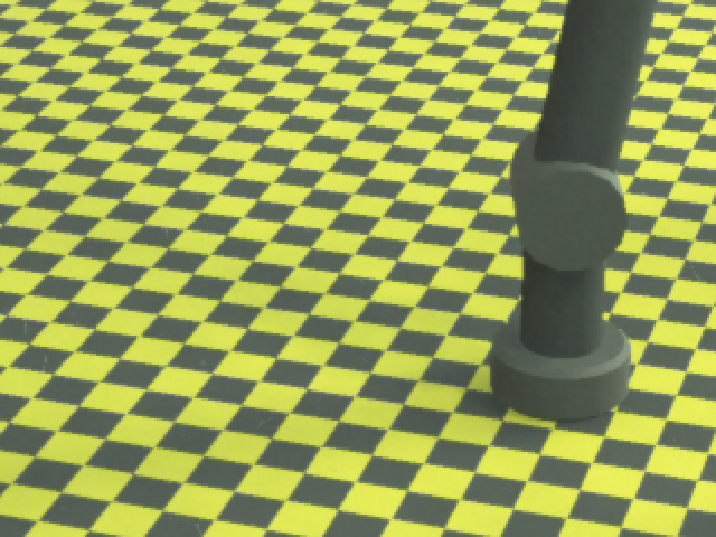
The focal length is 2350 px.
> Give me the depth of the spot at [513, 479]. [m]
1.32 m.
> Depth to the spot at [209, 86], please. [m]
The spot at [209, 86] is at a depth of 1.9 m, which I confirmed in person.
1.9 m.
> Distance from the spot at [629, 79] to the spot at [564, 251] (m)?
0.11 m.
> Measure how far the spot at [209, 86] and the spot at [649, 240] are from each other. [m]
0.43 m.
